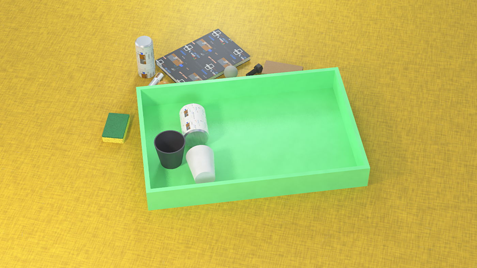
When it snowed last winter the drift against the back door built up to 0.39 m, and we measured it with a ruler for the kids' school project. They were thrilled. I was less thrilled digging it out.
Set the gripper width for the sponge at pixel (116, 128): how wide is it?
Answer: My estimate is 0.07 m.
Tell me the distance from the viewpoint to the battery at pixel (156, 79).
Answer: 2.72 m, roughly.
